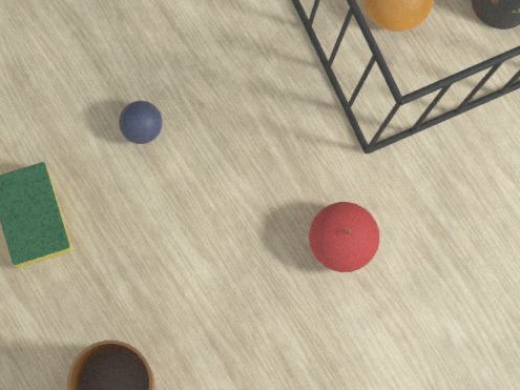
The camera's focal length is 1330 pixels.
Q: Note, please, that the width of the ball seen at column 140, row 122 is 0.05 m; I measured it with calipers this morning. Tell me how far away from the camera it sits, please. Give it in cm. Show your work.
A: Real span = 5.0 cm (from the question)
Edge pixels: (119, 122), (162, 122)
Apparent span = 162 - 119 = 43 px
Distance from the camera = focal length × real span / apparent span = 1330 × 5.0 / 43 = 154.7 cm
